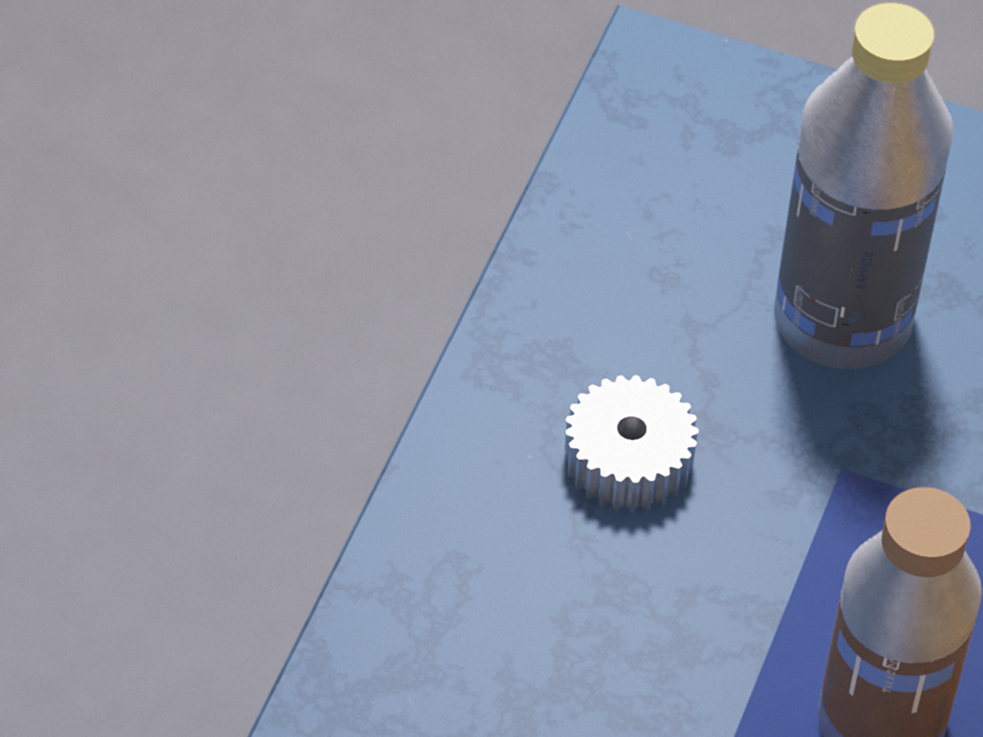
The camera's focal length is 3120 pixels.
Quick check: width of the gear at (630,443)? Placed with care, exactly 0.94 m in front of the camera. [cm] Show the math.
Distance ≈ 94.0 cm (from the question)
Edge pixels: (565, 438), (695, 448)
Span in the image = √((695 - 565)² + (448 - 438)²) = 130 px
True span = distance × span in the image / focal length = 94.0 × 130 / 3120 = 3.9 cm
